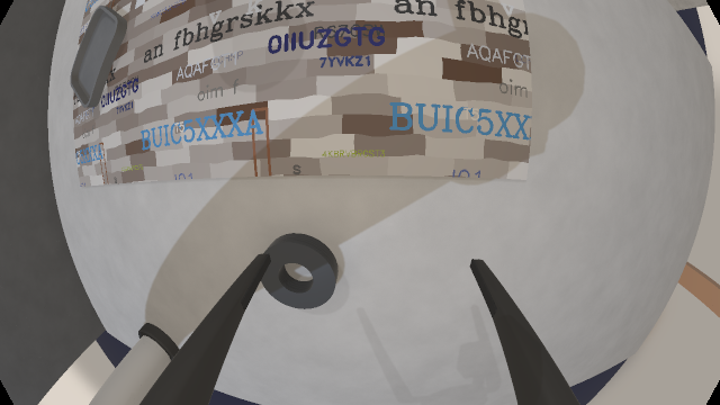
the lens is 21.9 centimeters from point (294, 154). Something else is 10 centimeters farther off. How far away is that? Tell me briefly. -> It works out to 31.9 centimeters.
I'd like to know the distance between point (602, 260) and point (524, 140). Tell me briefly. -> It comes to 25.4 centimeters.
